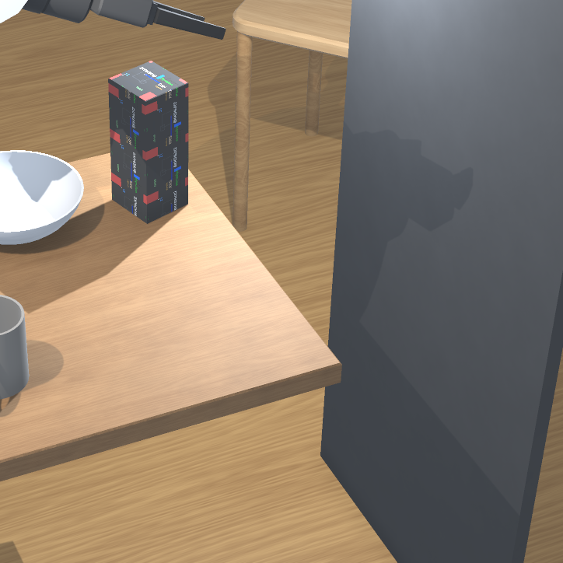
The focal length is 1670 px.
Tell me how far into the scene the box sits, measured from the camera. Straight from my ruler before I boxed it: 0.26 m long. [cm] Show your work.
Real size: about 26.0 cm, as given
Edge pixels: (148, 62), (148, 222)
Apparent size = 222 - 62 = 160 px
Depth = focal length * real size / apparent size = 1670 * 26.0 / 160 = 271.4 cm
